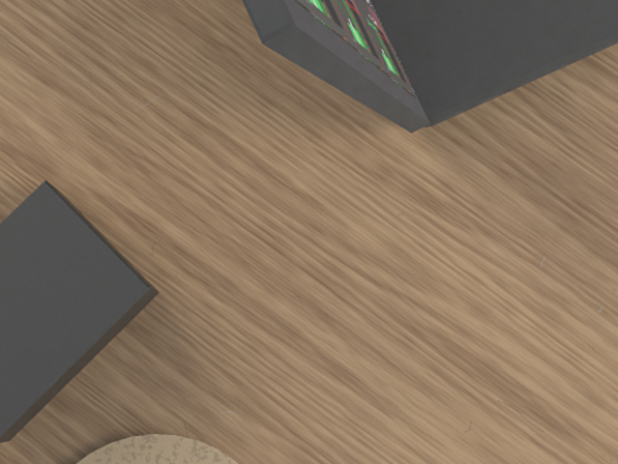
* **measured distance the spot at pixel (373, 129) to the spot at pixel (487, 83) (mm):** 47
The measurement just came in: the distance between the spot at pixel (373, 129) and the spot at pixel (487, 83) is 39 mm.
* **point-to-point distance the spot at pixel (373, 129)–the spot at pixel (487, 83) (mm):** 39
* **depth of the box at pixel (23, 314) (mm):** 360
